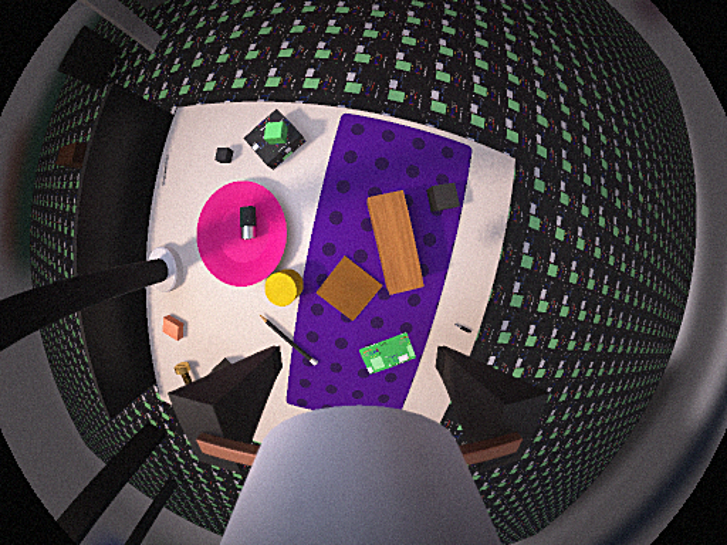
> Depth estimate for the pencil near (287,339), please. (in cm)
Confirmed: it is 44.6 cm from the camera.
44.6 centimeters
